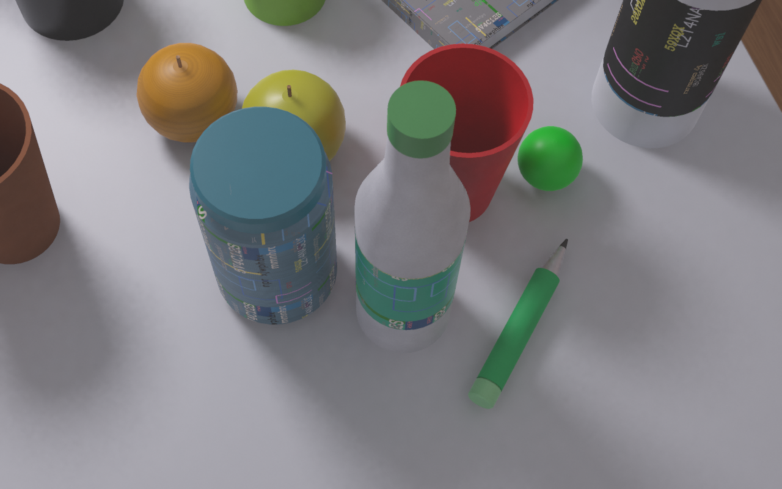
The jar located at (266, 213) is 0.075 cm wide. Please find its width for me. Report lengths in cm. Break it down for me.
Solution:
0.075 cm can't be right, so I'll go by the picture.
Distance from the camera ≈ 56.6 cm
Edge pixels: (202, 235), (332, 194)
Size in the image = √((332 − 202)² + (235 − 194)²) = 136 px
Focal length ≈ 1050 px
Real size = distance from the camera × size in the image ÷ focal length = 56.6 × 136 ÷ 1050 = 7.3 cm
